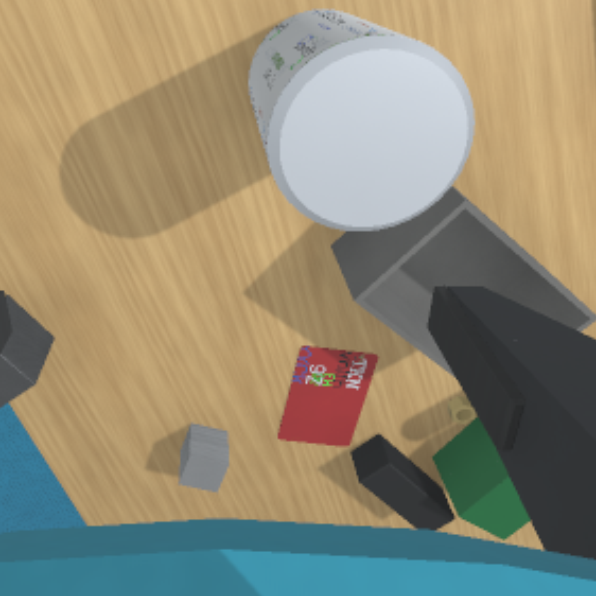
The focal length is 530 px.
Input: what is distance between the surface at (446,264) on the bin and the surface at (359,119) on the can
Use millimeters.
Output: 188
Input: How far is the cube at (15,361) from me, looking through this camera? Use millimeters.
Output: 307
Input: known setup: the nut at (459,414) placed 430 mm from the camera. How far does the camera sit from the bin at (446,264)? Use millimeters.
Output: 355
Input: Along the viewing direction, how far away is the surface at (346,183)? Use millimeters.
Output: 196
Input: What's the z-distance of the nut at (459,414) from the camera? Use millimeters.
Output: 430
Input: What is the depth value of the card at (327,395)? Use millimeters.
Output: 408
